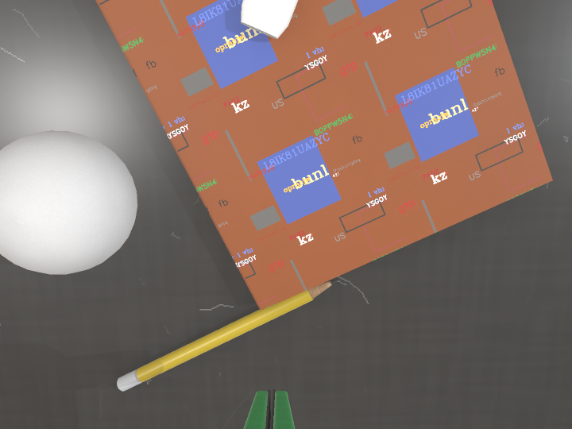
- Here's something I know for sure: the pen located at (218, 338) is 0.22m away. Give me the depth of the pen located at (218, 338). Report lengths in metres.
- 0.22 m
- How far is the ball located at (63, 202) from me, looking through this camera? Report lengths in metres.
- 0.156 m
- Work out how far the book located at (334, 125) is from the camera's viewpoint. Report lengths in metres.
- 0.193 m
